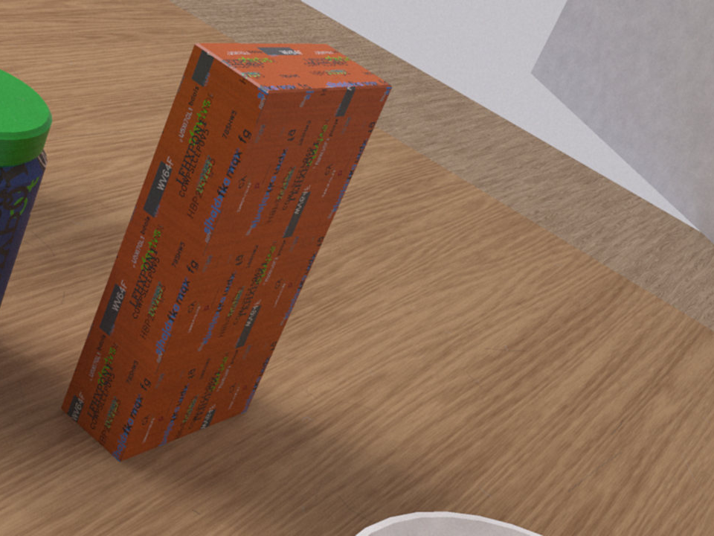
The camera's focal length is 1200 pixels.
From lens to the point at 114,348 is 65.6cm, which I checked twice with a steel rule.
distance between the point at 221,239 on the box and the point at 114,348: 9.5cm
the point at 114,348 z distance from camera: 65.6cm
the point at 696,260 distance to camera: 572.1cm
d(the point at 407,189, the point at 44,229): 46.8cm
